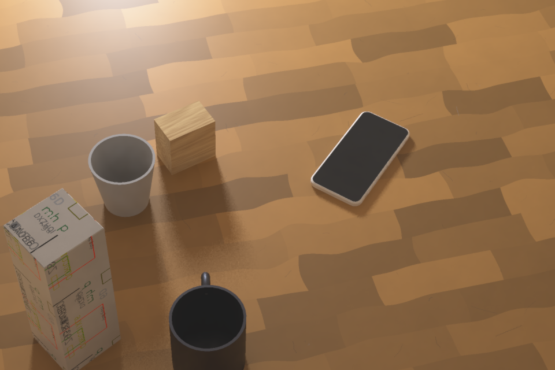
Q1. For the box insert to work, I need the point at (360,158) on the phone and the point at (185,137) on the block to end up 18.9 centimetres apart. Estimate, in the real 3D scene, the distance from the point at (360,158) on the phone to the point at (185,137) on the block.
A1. approx. 23 centimetres

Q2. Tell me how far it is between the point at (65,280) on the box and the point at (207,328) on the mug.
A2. approx. 22.1 centimetres

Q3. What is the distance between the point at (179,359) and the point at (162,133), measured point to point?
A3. approx. 31.2 centimetres

